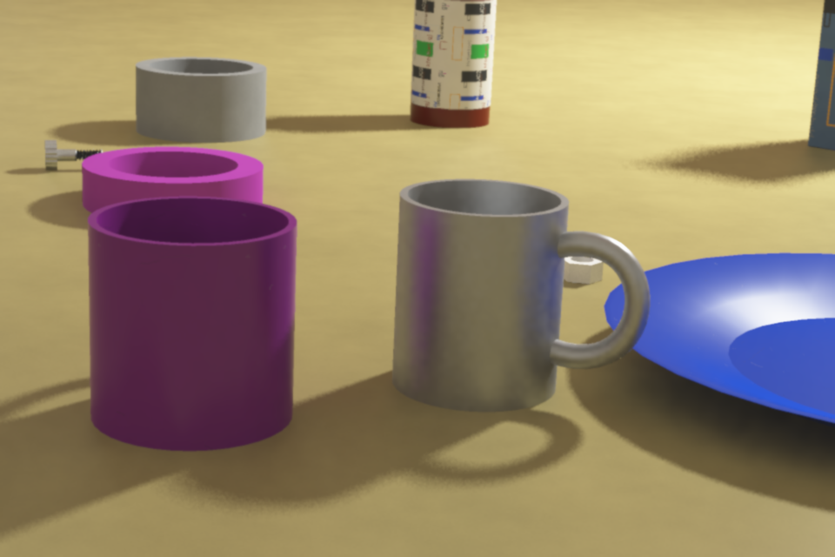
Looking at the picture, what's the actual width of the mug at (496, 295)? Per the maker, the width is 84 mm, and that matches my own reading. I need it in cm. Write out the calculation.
Real size = 8.4 cm (as stated)
So the width is 8.4 cm.
